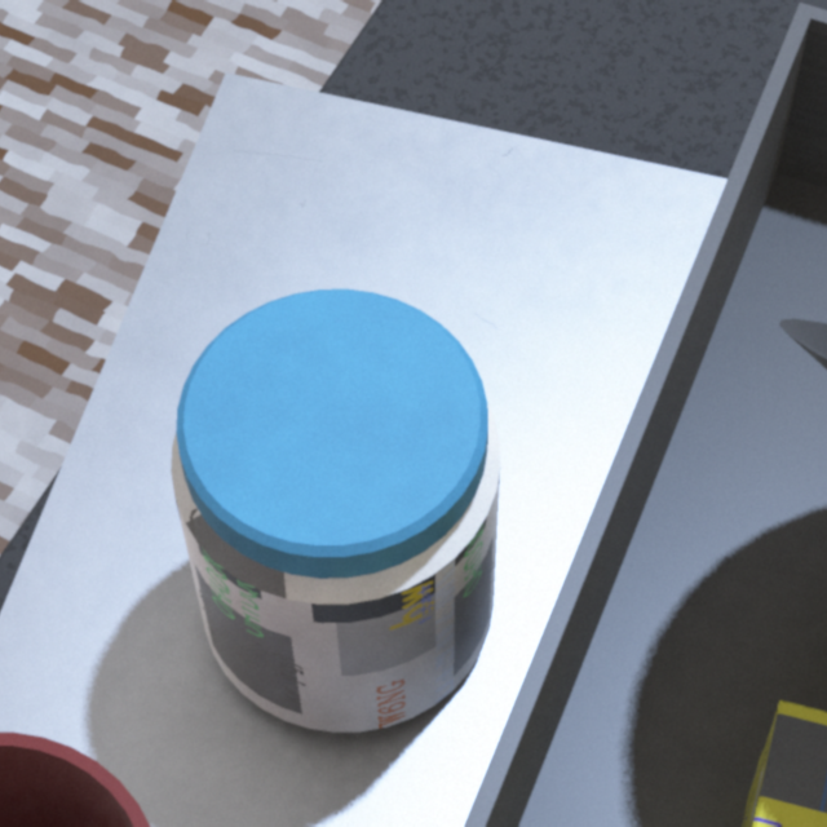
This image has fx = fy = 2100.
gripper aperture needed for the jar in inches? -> Approx. 3 inches
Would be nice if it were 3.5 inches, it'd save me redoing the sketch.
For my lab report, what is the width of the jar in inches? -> Approx. 3 inches
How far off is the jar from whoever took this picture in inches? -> Approx. 19.1 inches
